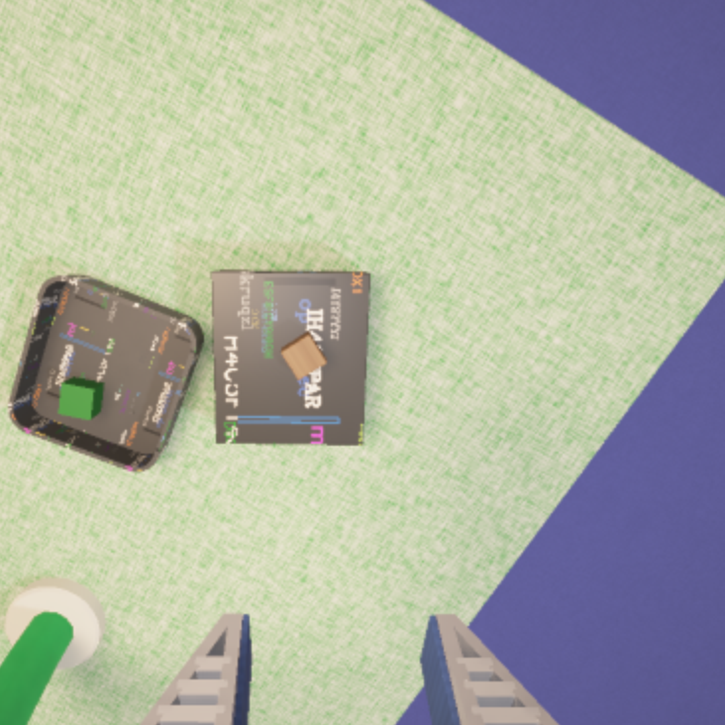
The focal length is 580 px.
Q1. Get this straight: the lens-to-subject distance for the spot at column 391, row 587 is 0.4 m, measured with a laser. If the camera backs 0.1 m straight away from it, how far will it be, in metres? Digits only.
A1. 0.5

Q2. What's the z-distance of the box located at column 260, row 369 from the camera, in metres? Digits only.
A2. 0.322

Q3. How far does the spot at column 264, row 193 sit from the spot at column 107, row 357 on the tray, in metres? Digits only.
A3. 0.139

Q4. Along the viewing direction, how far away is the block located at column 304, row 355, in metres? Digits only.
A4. 0.306

